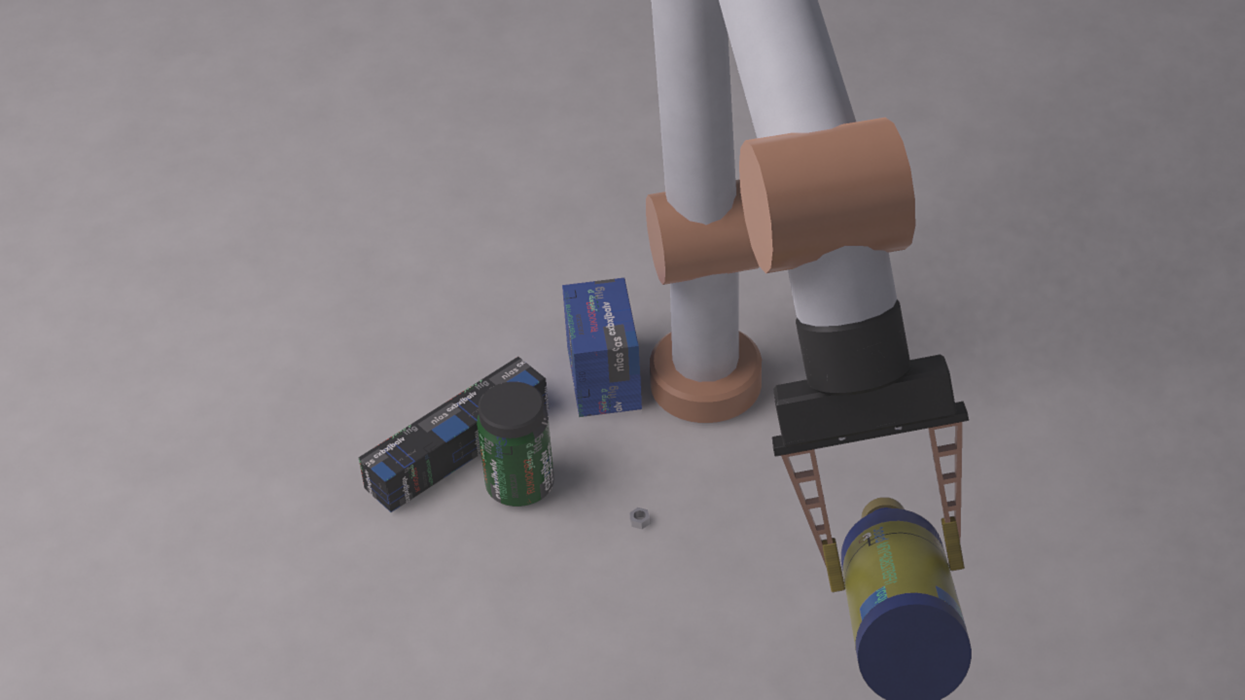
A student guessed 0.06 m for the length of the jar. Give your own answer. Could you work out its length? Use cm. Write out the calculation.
Distance: about 177.1 cm
Edge pixels: (509, 382), (521, 505)
Size in the image = sqrt((521 - 509)^2 + (505 - 382)^2) = 124 px
Focal length: about 2070 px
Physical size = distance * size in the image / focal length = 177.1 * 124 / 2070 = 10.6 cm
